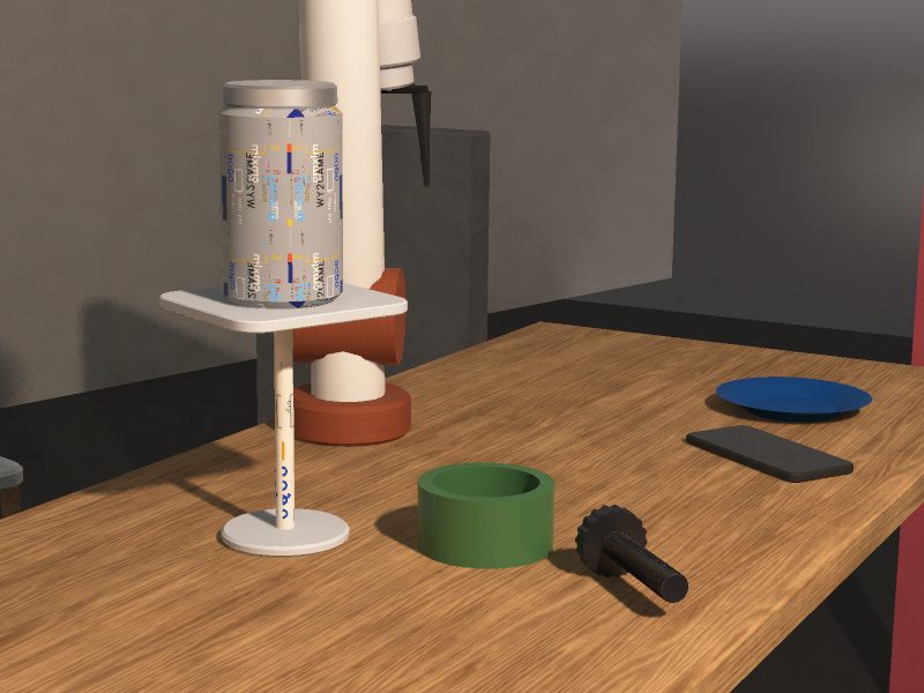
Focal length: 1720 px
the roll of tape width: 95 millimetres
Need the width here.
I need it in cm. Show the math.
True size ≈ 9.5 cm (as stated)
There's nothing to calculate: the width is 9.5 cm.
